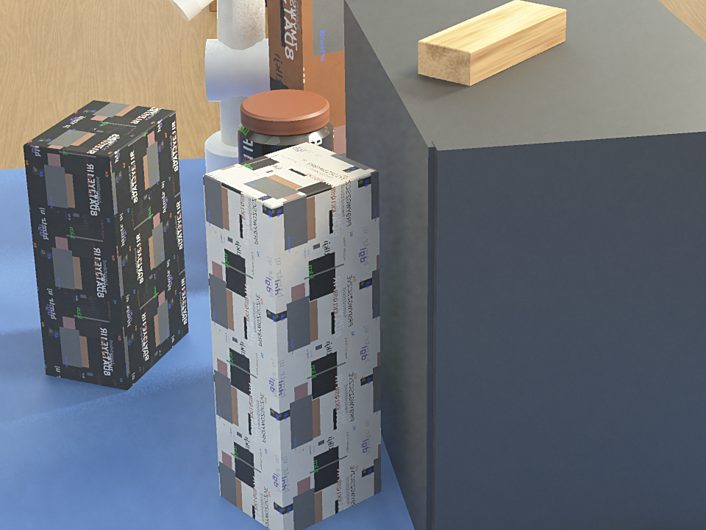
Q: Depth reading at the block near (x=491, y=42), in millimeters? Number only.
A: 992
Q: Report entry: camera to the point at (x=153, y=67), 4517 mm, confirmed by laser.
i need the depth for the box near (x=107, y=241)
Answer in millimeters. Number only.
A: 1240
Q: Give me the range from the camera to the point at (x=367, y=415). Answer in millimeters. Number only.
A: 1123
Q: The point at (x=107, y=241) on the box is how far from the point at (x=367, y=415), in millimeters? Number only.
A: 245
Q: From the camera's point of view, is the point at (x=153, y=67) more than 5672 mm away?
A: no
